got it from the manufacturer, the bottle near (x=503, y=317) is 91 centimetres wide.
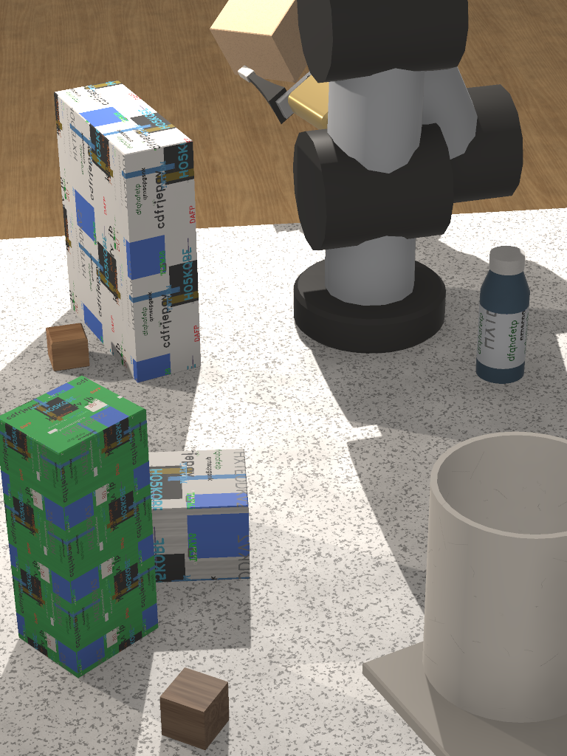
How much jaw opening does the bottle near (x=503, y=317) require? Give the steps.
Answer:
91 centimetres can't be right, so I'll go by the picture.
Distance from the camera ≈ 147.9 cm
Edge pixels: (479, 313), (528, 316)
Apparent size = sqrt((528 - 479)^2 + (316 - 313)^2) = 49 px
Focal length ≈ 1730 px
Real size = distance from the camera * apparent size / focal length = 147.9 * 49 / 1730 = 4.2 cm
